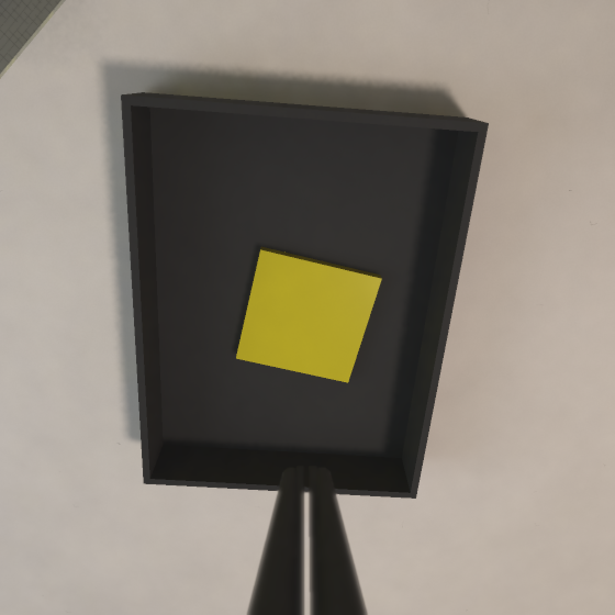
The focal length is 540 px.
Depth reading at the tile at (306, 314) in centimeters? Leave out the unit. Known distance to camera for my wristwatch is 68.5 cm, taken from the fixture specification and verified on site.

30

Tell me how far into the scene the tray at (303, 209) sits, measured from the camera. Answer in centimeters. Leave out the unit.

28.2

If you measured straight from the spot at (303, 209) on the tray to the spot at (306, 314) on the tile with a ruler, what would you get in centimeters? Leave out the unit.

5.8

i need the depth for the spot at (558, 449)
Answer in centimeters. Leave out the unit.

34.7

